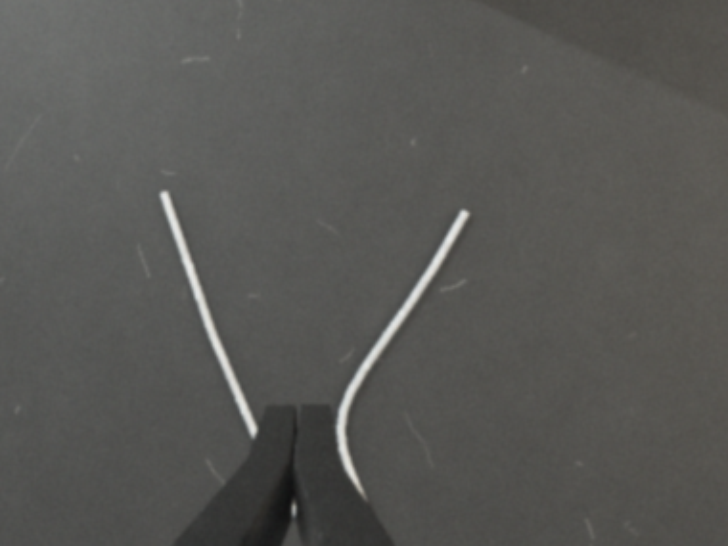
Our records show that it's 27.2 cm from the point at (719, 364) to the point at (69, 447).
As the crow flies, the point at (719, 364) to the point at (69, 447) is 27.2 cm.
